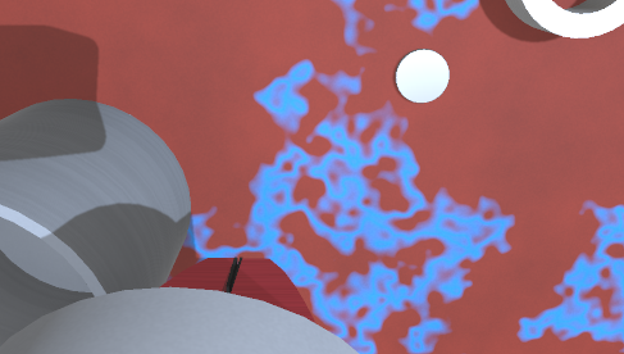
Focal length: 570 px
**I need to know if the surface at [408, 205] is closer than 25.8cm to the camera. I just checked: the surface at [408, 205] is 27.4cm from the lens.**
No

